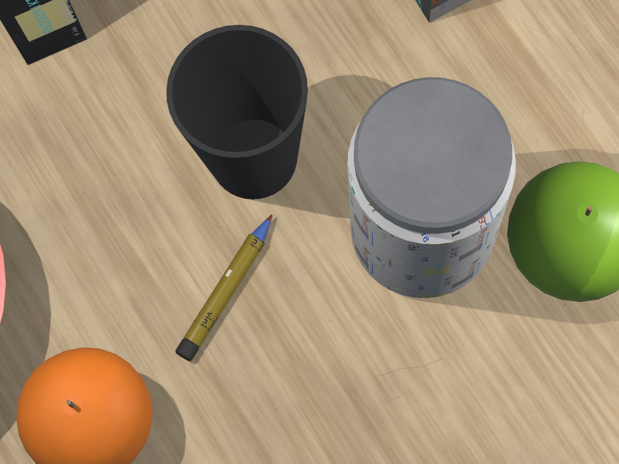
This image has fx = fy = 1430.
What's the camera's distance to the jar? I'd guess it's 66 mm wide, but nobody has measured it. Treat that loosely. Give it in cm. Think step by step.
Real size ≈ 8.0 cm
Edges: (348, 187), (511, 187)
Size in the image = 511 − 348 = 163 px
Distance from the camera = focal length × real size ÷ size in the image = 1430 × 8.0 ÷ 163 = 70.2 cm
